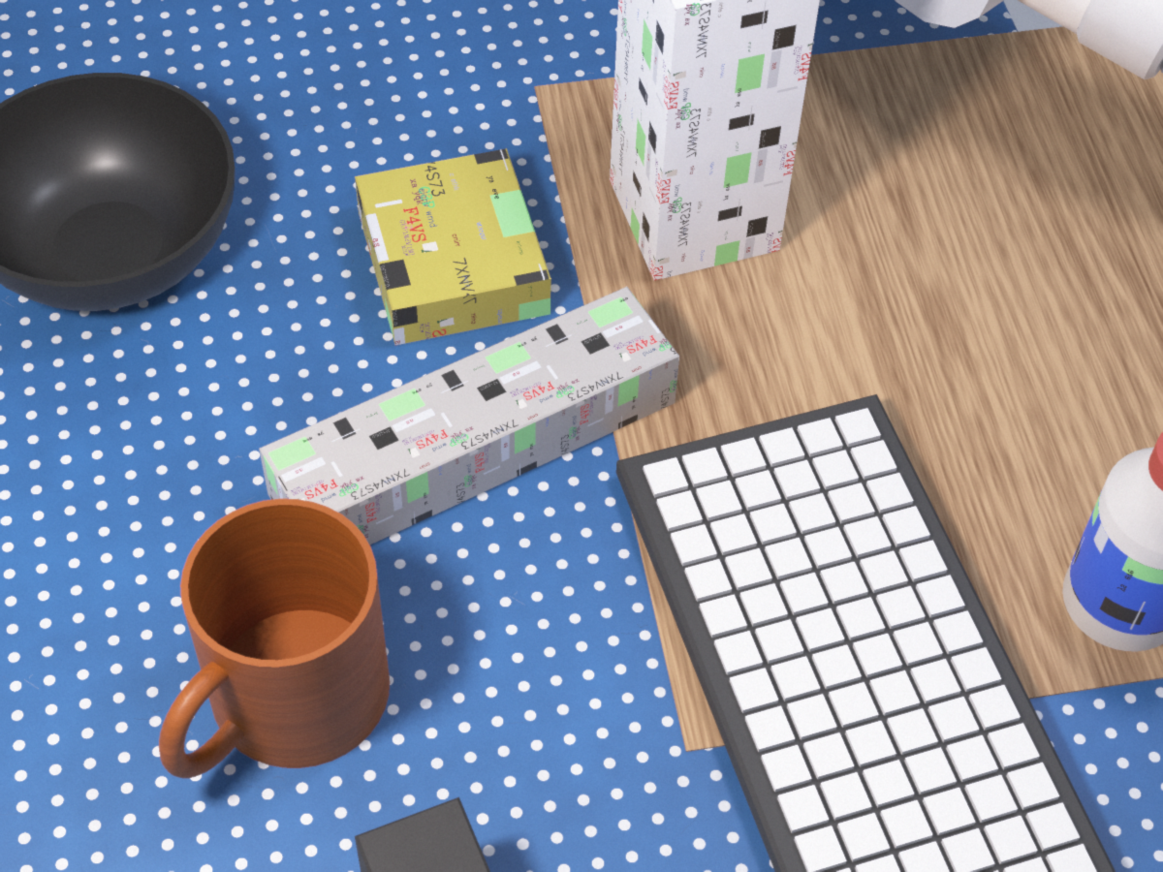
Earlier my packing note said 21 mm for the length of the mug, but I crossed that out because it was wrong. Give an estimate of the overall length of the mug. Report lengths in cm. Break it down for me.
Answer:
Depth ≈ 82.5 cm
Edges: (254, 503), (279, 766)
Size in the image = √((279 − 254)² + (766 − 503)²) = 264 px
Focal length ≈ 2000 px
True size = depth × size in the image ÷ focal length = 82.5 × 264 ÷ 2000 = 10.9 cm
